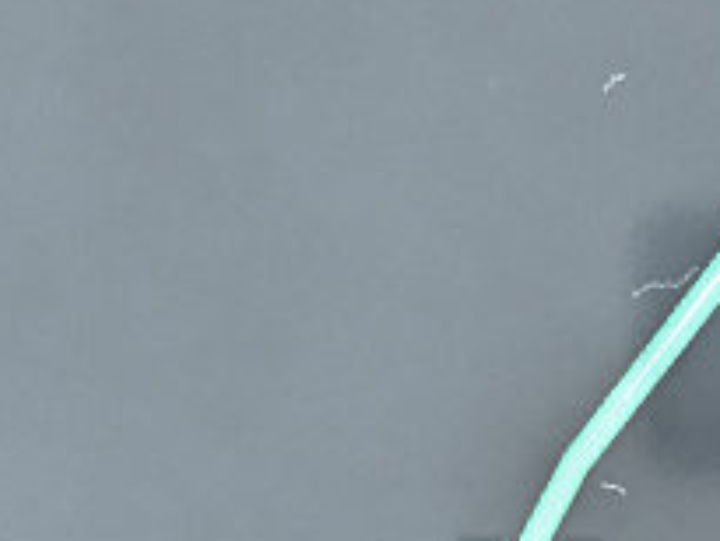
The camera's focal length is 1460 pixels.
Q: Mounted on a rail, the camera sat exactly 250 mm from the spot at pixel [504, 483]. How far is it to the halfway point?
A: 125 mm
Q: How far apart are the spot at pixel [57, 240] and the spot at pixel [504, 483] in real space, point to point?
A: 85 mm
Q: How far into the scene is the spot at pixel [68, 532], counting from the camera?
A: 263 mm
